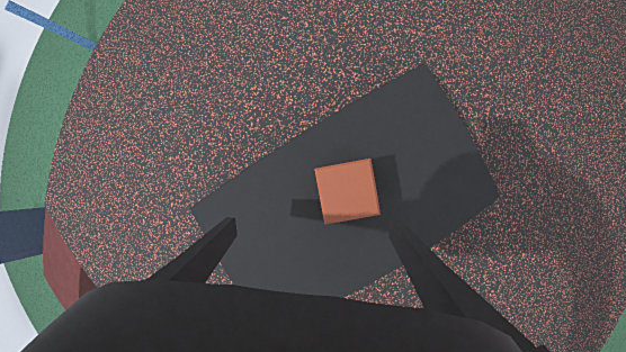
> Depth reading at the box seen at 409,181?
Close to 5.9 inches.
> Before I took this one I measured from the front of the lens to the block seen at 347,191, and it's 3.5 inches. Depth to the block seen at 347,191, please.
The camera is 3.5 inches from the block seen at 347,191.
